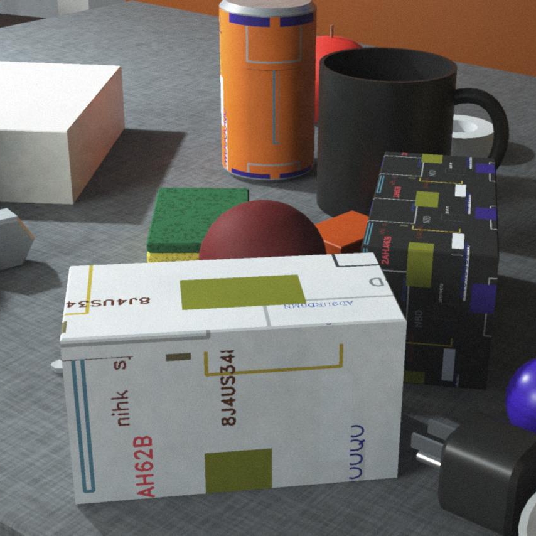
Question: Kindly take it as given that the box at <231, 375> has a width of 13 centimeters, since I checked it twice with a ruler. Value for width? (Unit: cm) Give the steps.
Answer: Physical size = 13.0 cm (as stated)
Answer: 13.0 cm
